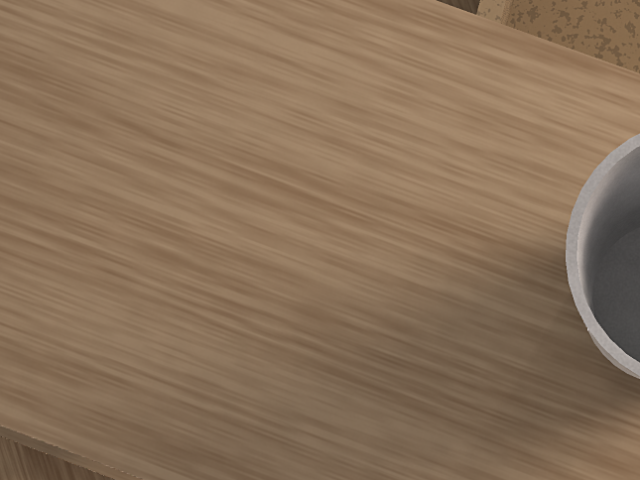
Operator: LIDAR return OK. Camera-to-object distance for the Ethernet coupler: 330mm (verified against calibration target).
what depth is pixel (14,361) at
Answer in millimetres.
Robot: 697mm
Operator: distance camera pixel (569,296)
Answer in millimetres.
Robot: 695mm
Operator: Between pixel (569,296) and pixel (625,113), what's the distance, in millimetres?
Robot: 58mm
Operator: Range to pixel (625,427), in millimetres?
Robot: 688mm
